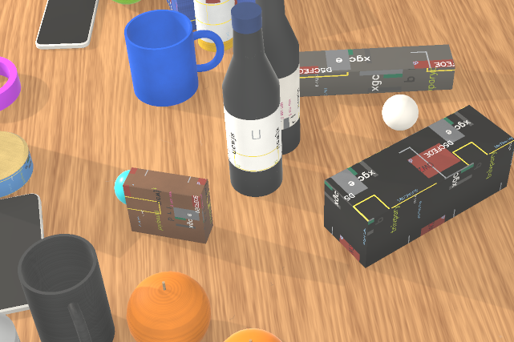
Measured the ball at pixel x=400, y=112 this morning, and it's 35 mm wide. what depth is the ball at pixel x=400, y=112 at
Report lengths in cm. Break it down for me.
Actual span ≈ 3.5 cm (as stated)
Opposite edges: (382, 112), (418, 112)
Span in the image = 418 − 382 = 36 px
Focal length ≈ 930 px
Distance from the camera = focal length × actual span ÷ span in the image = 930 × 3.5 ÷ 36 = 90.4 cm
